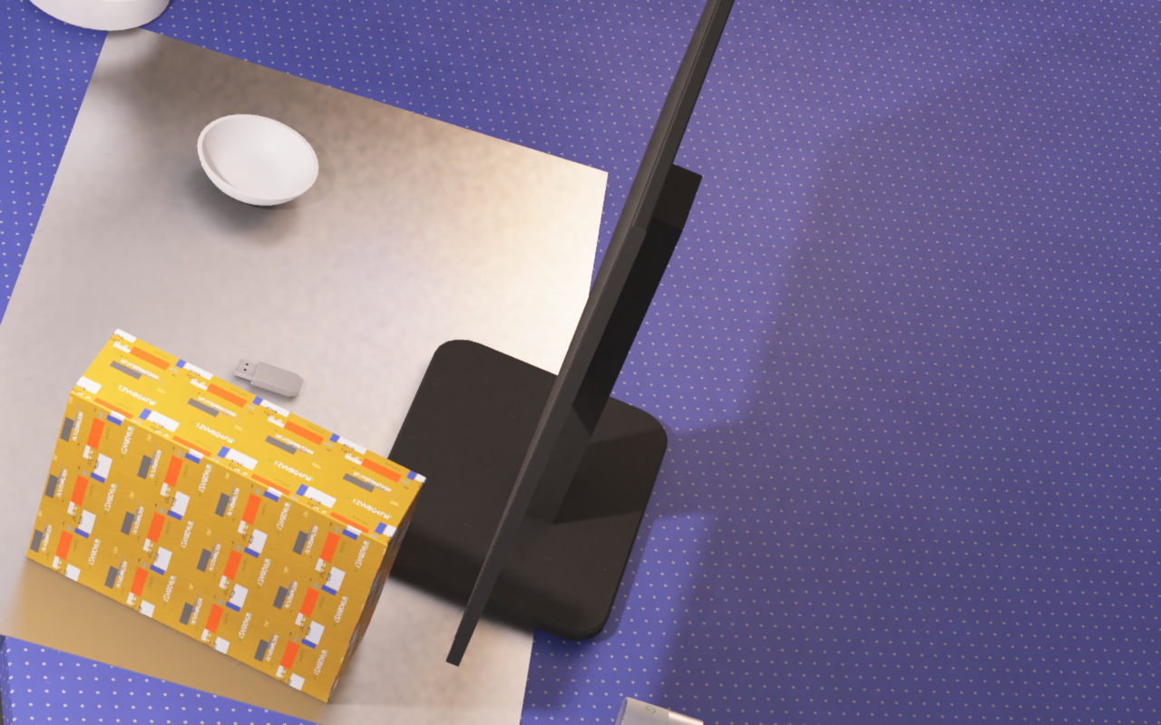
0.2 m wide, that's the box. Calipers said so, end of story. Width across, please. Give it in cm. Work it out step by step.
Physical size ~ 20.0 cm (as stated)
There's nothing to calculate: the width is 20.0 cm.
